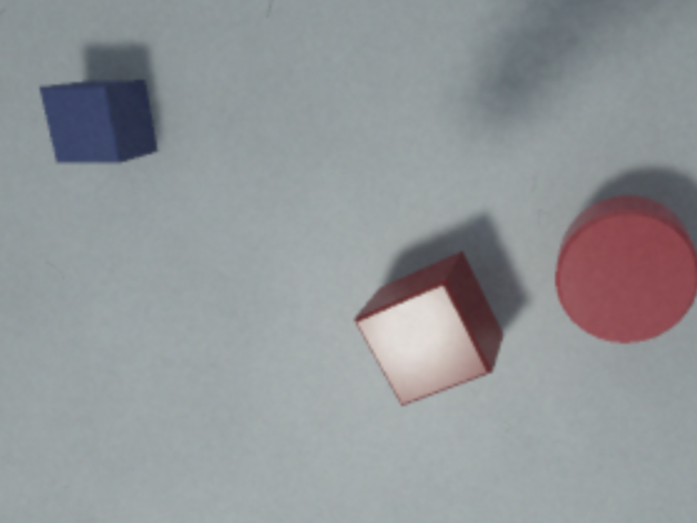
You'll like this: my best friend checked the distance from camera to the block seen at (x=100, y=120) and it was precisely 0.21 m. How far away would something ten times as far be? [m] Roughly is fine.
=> That would be 2.1 m.
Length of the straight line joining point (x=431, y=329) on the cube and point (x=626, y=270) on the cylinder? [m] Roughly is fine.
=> It comes to 0.05 m.
